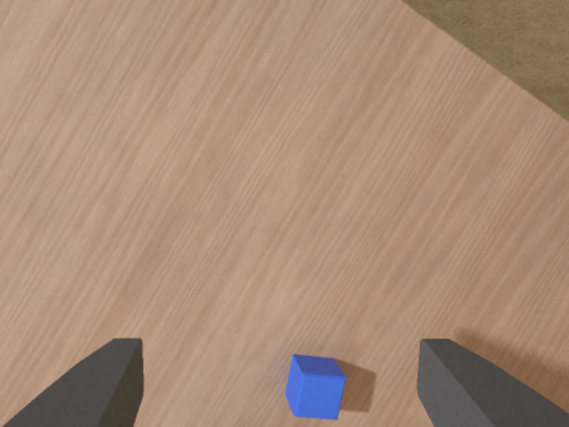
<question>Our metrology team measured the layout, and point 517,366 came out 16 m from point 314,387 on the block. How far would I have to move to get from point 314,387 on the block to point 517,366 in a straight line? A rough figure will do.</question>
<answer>About 16cm, going by the photo. Is 16 m a typo?</answer>
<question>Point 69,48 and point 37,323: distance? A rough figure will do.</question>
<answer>~17cm</answer>
